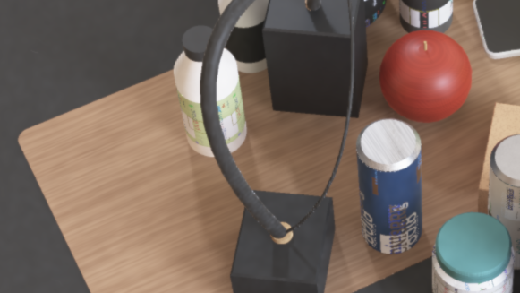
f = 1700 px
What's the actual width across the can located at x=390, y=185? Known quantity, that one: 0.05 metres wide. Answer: 0.05 metres
